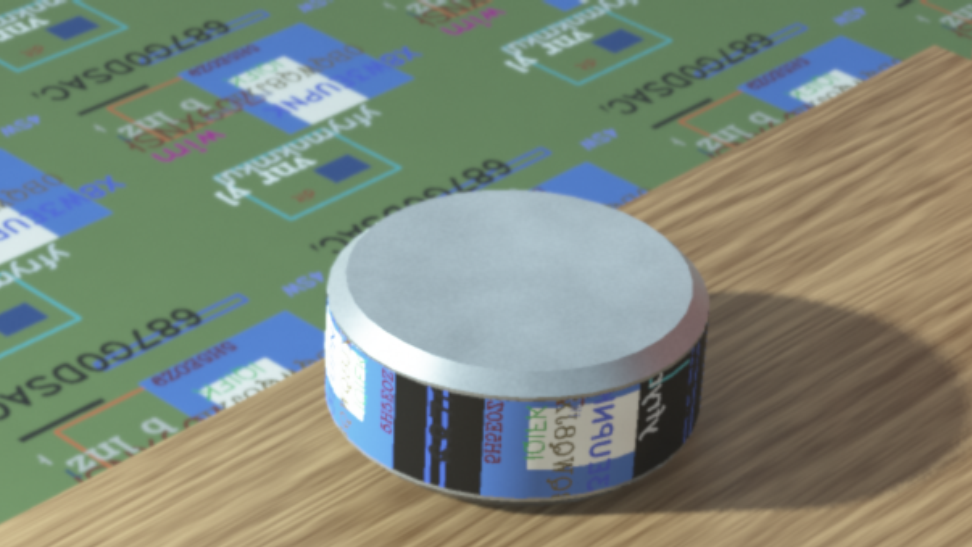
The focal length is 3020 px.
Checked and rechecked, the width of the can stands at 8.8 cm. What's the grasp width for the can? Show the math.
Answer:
Physical span: about 8.8 cm, as given
So the width is 8.8 cm.
